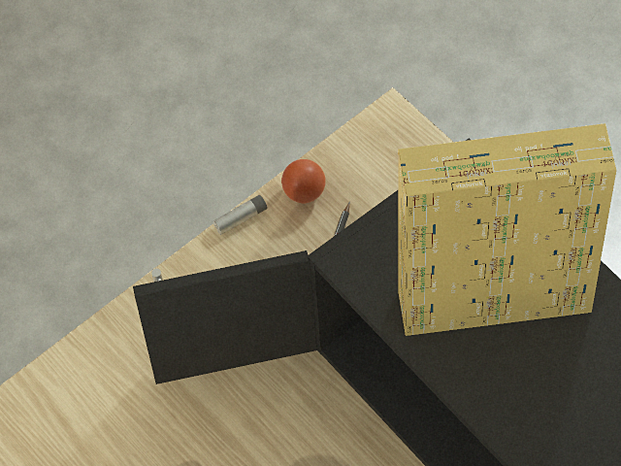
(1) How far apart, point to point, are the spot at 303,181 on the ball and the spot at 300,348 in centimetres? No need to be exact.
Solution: It comes to 22 cm.
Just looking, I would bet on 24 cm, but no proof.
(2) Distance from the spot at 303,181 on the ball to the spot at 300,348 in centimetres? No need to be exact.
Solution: Approximately 22 cm.
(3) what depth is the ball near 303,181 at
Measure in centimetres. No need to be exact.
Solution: Approximately 250 cm.
